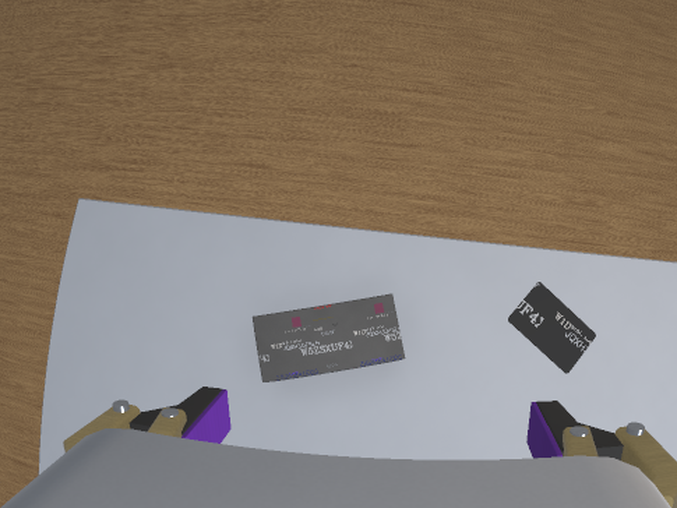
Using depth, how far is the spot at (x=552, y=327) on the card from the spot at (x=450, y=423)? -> 141 millimeters
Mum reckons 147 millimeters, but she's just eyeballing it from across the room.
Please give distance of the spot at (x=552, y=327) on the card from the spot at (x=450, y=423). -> 141 millimeters
